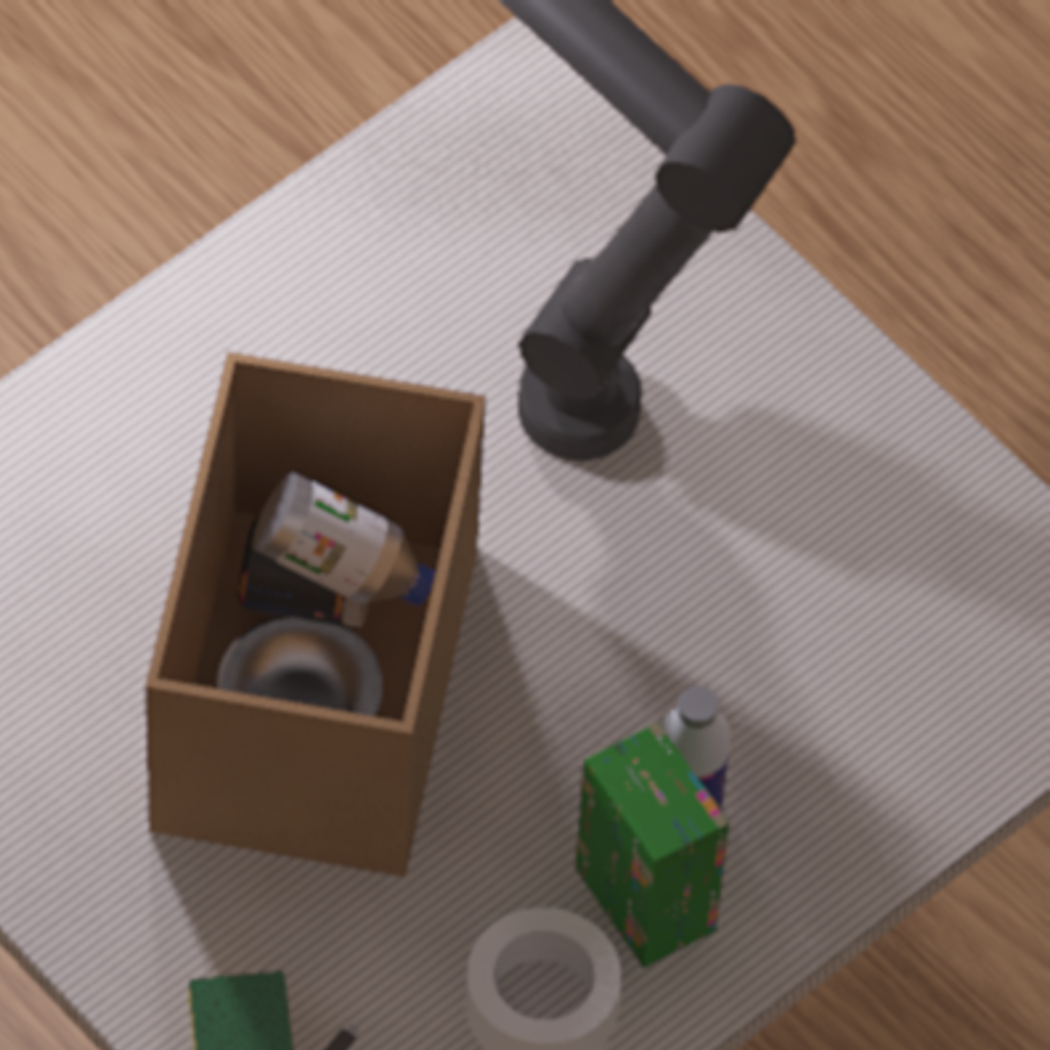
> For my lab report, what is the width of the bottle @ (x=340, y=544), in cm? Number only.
6
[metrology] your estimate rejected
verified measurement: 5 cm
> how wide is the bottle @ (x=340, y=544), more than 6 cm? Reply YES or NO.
NO.
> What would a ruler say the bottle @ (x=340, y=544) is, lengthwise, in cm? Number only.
12
